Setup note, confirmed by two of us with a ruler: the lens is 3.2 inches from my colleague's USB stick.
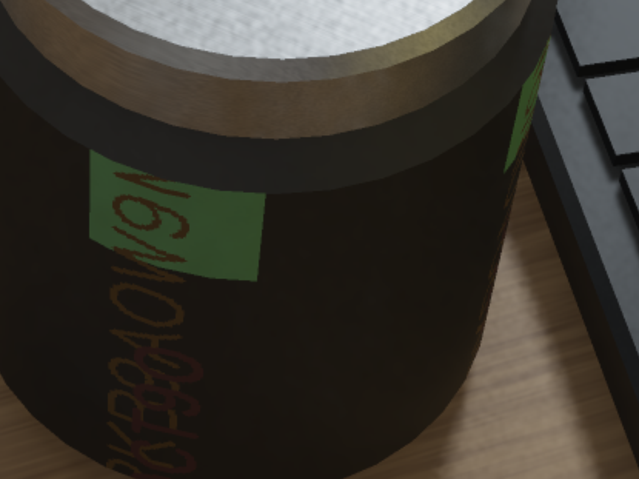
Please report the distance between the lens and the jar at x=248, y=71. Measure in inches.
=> The camera is 12.2 inches from the jar at x=248, y=71.
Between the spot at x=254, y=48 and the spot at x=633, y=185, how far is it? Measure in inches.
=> Estimated: 4.5 inches.
